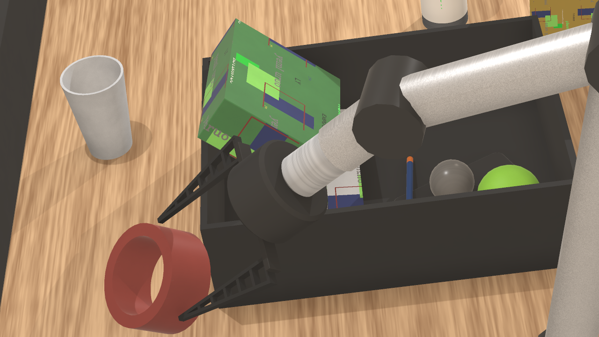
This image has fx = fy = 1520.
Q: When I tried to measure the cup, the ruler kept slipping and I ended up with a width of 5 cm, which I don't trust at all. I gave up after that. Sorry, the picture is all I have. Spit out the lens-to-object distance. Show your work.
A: Physical size ≈ 6.7 cm
Endpoints: (75, 118), (126, 96)
Apparent size = √((126 - 75)² + (118 - 96)²) = 56 px
Distance from the camera = focal length × physical size / apparent size = 1520 × 6.7 / 56 = 181.9 cm
